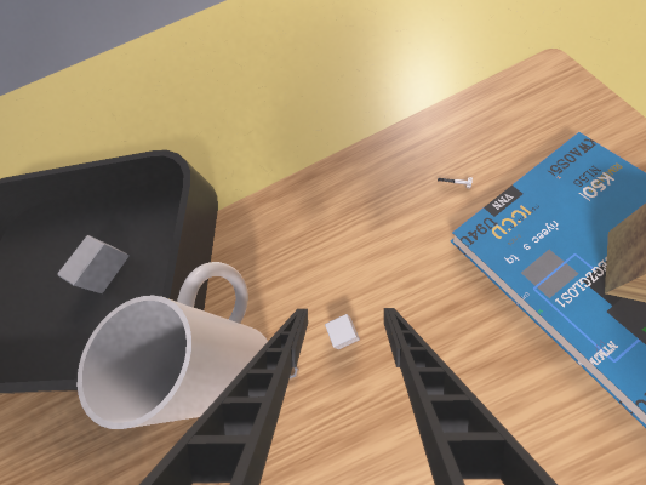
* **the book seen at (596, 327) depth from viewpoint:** 197mm
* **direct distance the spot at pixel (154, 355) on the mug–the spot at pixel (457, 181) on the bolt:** 281mm
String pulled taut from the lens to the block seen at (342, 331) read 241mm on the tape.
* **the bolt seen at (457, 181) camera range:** 281mm
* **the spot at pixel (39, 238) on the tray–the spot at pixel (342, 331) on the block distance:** 382mm
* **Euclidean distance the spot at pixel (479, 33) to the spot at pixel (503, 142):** 158mm
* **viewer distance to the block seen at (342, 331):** 241mm
